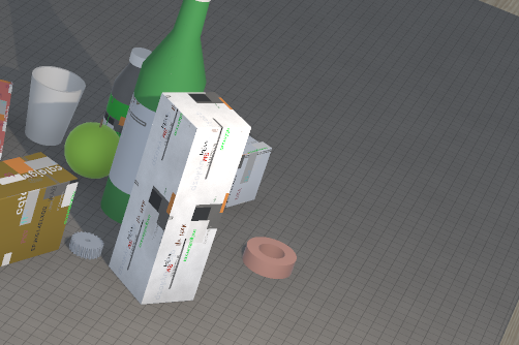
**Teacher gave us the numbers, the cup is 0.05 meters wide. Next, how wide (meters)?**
Using the given value, 0.05 meters.

